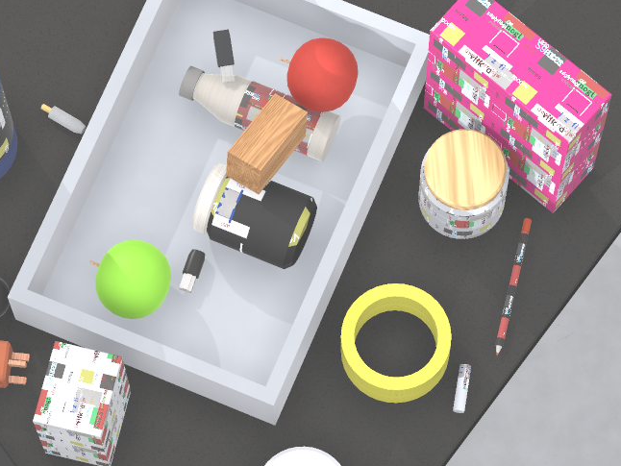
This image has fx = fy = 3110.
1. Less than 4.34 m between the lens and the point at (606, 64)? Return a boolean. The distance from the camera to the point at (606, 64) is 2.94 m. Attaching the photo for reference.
True
